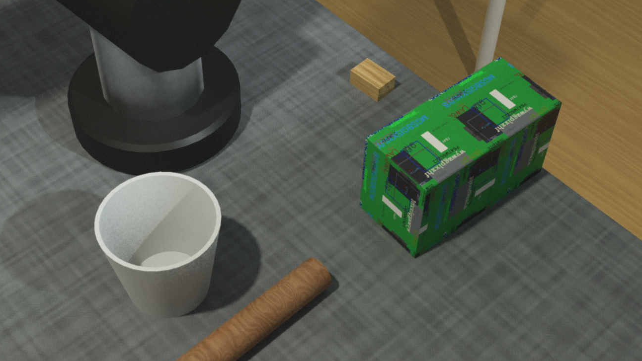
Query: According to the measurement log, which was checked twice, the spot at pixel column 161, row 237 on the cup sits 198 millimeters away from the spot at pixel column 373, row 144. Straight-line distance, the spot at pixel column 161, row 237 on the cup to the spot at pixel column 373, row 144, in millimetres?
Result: 198 millimeters
